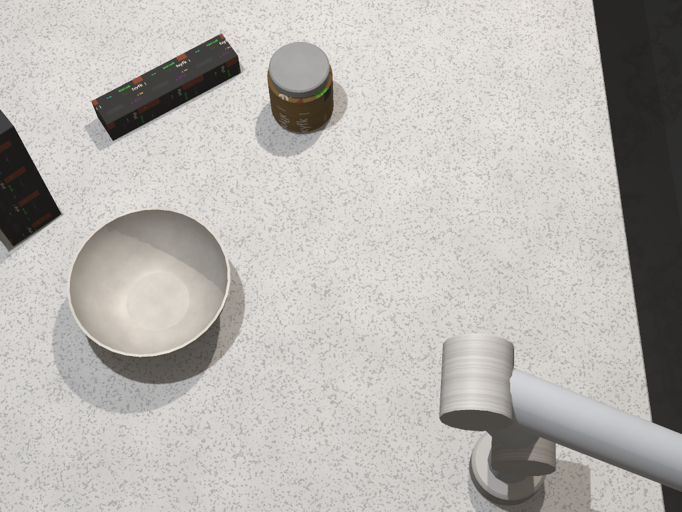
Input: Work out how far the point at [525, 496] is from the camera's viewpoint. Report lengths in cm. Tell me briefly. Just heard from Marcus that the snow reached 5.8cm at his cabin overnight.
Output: About 115.7cm from the camera.
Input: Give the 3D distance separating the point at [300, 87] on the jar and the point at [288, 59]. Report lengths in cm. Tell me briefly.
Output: 4.4cm
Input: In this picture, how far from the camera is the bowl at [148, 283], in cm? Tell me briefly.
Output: That's 130.1cm.
